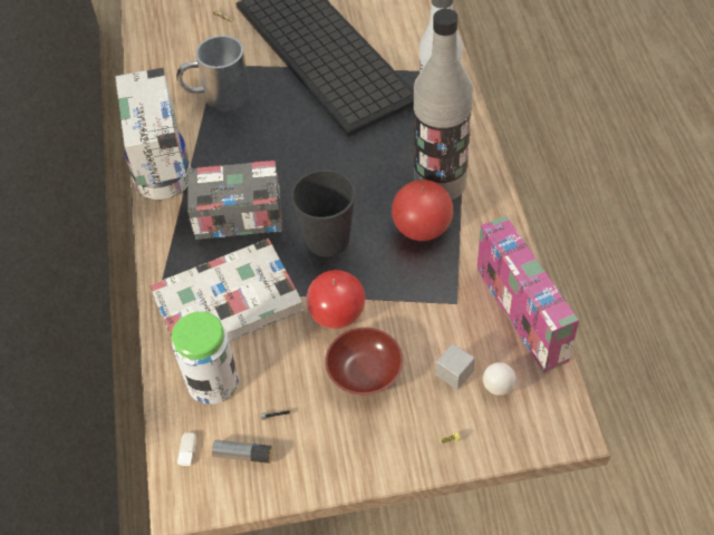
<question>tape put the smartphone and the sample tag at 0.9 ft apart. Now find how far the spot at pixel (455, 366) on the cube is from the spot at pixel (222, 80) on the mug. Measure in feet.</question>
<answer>1.9 ft or so.</answer>
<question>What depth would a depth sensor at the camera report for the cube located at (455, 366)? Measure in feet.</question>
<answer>Approximately 4.1 ft.</answer>
